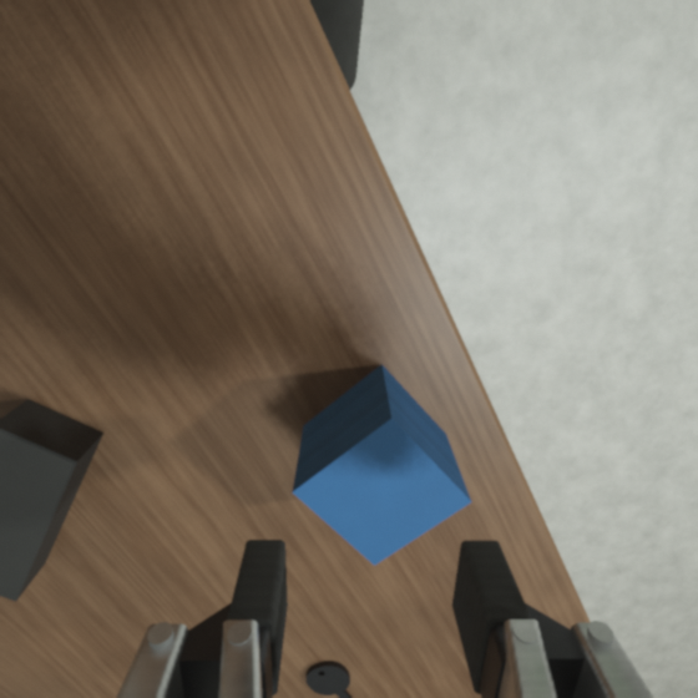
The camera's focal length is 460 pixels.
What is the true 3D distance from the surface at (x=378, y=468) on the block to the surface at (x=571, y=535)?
Approx. 147.9 cm
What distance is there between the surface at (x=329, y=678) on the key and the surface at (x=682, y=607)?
Approx. 176.7 cm
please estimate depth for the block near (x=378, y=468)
Approx. 16.2 cm
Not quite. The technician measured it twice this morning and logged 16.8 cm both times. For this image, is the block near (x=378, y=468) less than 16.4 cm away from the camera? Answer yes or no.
No
